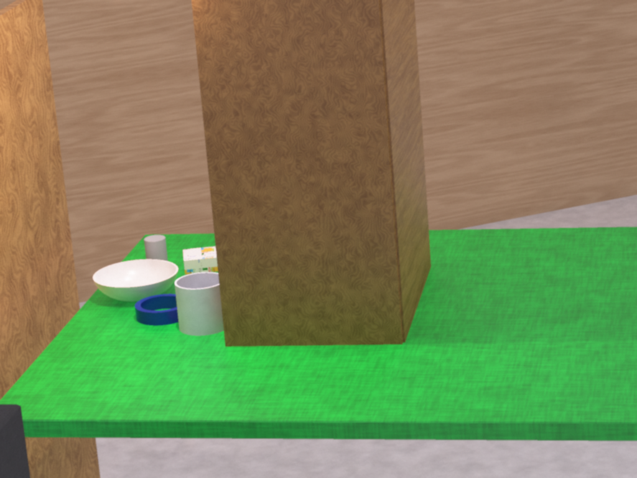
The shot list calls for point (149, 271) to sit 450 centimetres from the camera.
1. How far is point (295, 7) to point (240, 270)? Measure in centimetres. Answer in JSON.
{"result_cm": 45}
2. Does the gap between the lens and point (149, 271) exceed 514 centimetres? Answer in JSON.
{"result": false}
